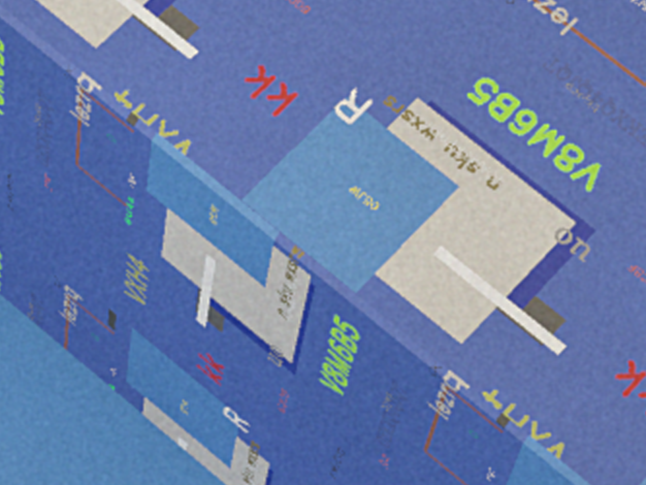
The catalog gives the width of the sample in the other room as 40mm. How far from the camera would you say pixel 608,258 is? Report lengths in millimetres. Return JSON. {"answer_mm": 334}
